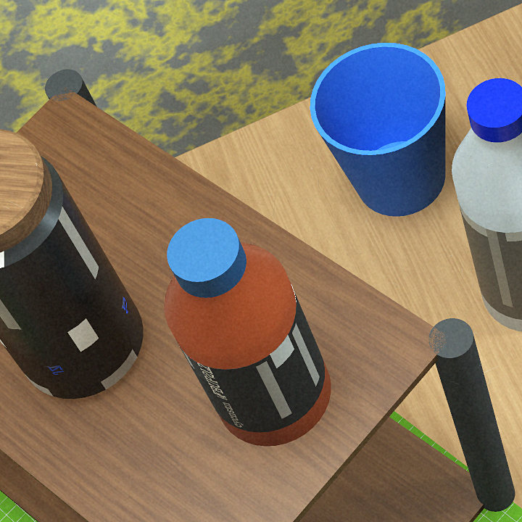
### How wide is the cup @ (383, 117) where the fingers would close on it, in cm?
7.3 cm

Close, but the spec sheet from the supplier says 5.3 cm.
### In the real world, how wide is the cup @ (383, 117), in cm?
5.3 cm

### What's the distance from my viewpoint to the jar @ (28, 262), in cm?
53.8 cm

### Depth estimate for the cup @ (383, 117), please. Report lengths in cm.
78.7 cm

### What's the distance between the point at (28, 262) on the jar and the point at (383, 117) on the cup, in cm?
28.3 cm

